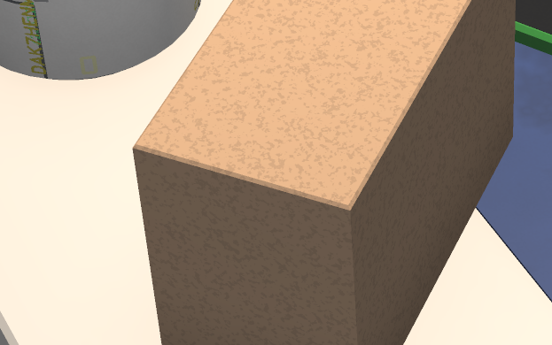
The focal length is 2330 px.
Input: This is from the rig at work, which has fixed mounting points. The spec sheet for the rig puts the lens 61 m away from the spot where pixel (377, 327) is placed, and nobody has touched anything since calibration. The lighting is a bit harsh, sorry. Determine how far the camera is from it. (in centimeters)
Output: Roughly 61.3 centimetres. The 61 m figure must have the wrong number or unit.
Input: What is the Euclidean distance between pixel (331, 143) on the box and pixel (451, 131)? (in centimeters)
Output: Around 6.1 centimetres.
